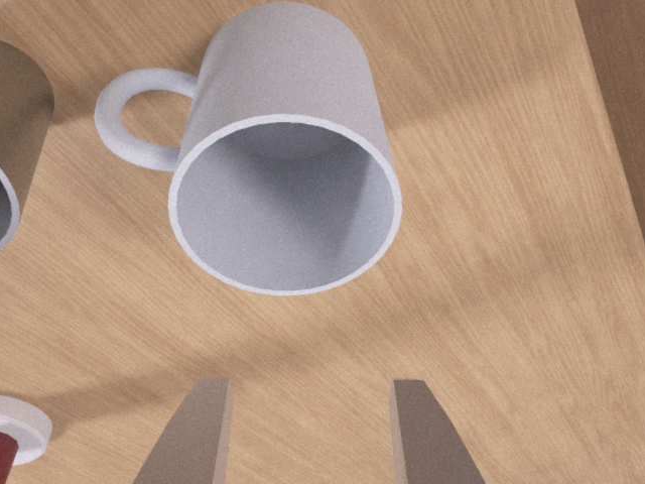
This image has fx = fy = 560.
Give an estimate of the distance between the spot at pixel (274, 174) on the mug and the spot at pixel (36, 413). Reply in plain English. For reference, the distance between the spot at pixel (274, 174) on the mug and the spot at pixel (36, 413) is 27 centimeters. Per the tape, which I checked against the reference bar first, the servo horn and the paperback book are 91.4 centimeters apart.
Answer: 27 centimeters, as you mentioned.
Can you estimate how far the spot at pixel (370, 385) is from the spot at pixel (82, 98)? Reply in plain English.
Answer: It comes to 26.2 centimeters.
